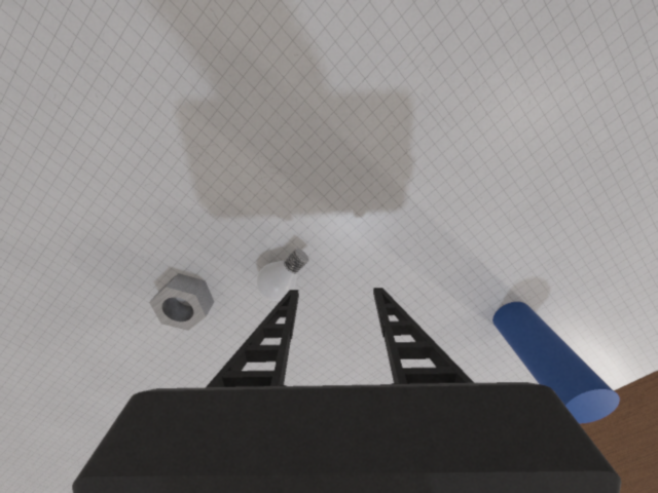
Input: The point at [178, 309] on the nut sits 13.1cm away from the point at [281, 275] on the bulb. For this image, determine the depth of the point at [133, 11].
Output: Depth: 20.3cm.
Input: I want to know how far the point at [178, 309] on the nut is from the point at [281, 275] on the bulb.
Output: I get 13.1cm.
